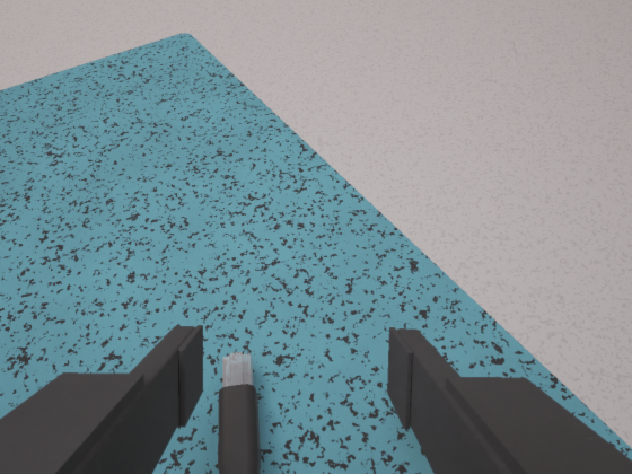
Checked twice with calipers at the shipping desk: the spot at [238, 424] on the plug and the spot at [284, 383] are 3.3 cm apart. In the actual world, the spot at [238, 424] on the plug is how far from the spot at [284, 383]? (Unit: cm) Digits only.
3.3

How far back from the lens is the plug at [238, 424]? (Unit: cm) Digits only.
18.2

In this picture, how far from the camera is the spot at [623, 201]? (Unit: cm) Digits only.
27.8

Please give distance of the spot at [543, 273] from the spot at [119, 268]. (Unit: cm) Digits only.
23.3

